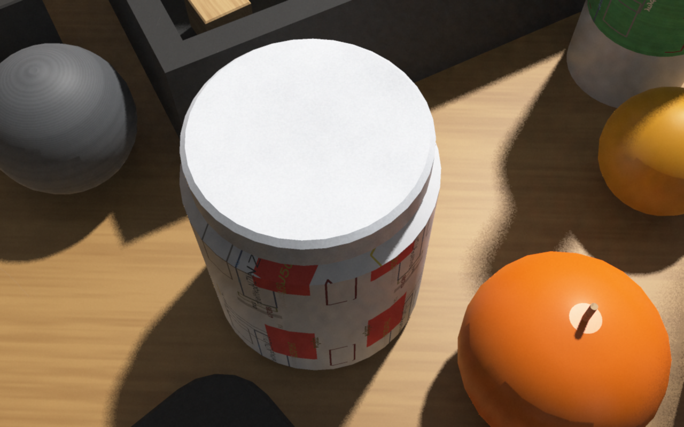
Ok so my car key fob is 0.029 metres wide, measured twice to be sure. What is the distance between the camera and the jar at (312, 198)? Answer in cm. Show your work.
True size ~ 8.3 cm
Edge pixels: (183, 204), (436, 204)
Apparent size = 436 - 183 = 253 px
Focal length ~ 760 px
Distance = focal length * true size / apparent size = 760 * 8.3 / 253 = 24.9 cm
